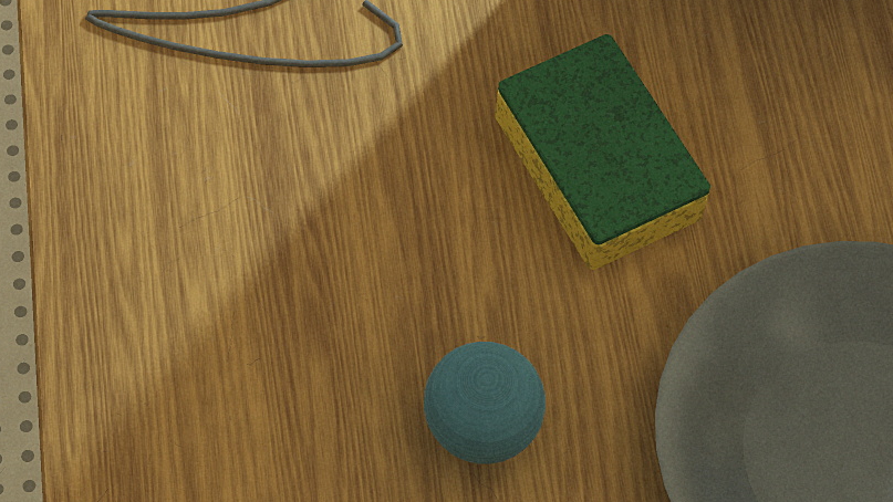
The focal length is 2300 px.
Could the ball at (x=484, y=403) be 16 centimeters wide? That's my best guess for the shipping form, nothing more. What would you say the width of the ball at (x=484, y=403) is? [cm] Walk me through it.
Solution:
Depth: about 105.9 cm
Endpoints: (424, 403), (544, 403)
Span in pixels = 544 - 424 = 120 px
True span = depth * span in pixels / focal length = 105.9 * 120 / 2300 = 5.5 cm
